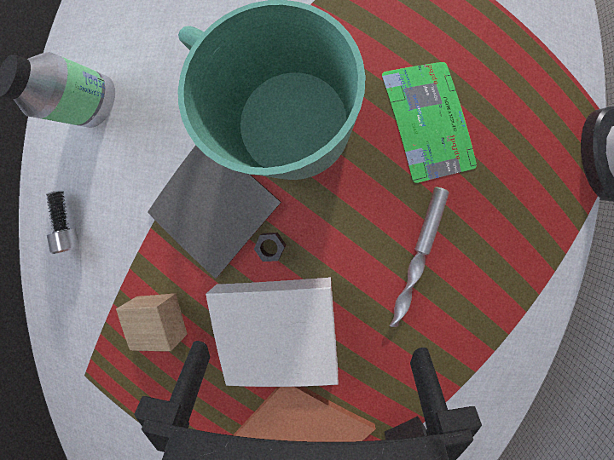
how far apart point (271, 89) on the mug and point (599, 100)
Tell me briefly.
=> Approximately 12.1 inches.
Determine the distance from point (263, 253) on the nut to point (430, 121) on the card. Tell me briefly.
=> roughly 6.1 inches
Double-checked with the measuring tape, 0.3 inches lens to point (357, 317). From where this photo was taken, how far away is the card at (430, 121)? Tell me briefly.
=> Estimated at 8.2 inches.
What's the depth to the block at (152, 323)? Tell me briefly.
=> It's about 8.3 inches away.
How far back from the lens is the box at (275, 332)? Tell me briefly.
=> 8.4 inches from the camera.
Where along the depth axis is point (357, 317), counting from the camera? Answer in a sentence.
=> Roughly 9.2 inches. The 0.3 inches figure must have the wrong number or unit.
